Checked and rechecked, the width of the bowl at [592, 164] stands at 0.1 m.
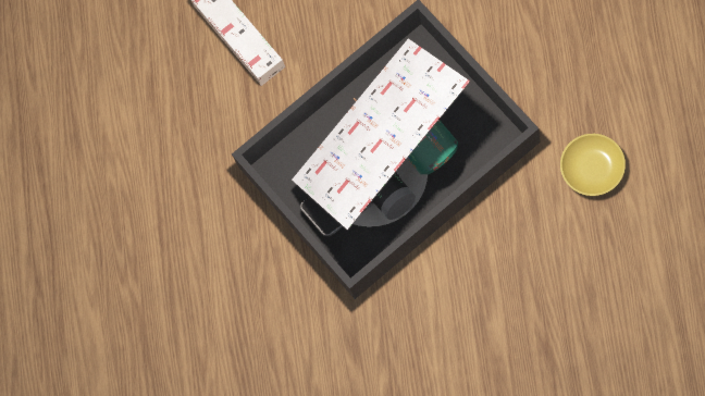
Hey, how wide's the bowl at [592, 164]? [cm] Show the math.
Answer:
True span = 10.0 cm (your figure)
Answer: 10.0 cm
